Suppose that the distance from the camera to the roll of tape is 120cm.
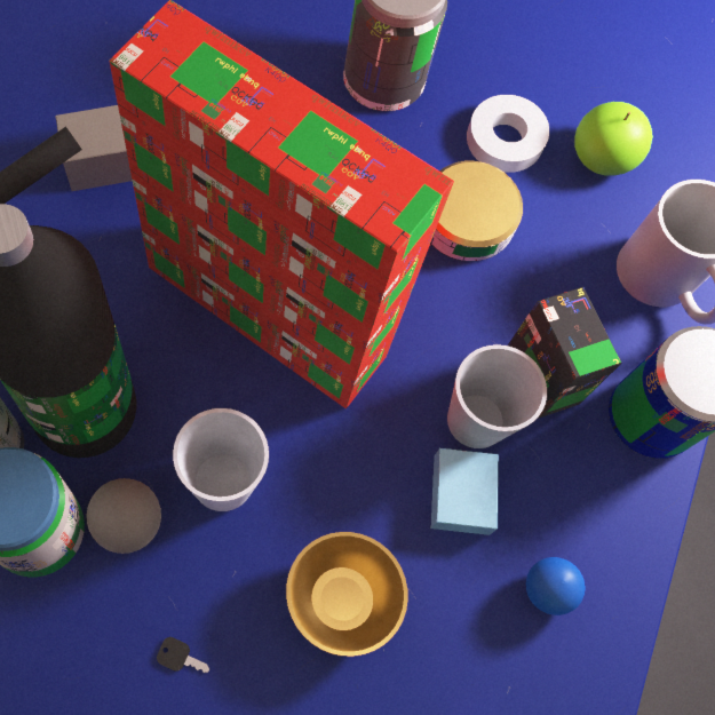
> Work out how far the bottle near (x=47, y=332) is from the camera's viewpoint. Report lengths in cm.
76.9 cm
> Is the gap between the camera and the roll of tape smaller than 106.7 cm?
No
